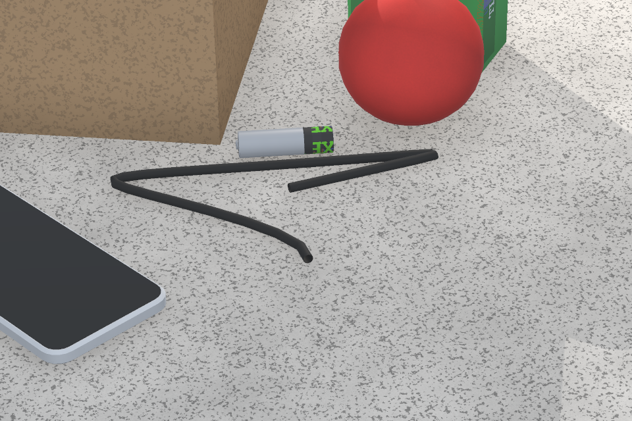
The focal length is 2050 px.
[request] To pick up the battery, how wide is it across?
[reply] ~14 millimetres
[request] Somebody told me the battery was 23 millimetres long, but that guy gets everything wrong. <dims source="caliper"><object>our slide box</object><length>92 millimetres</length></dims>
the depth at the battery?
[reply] ~1074 millimetres
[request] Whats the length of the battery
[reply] ~51 millimetres
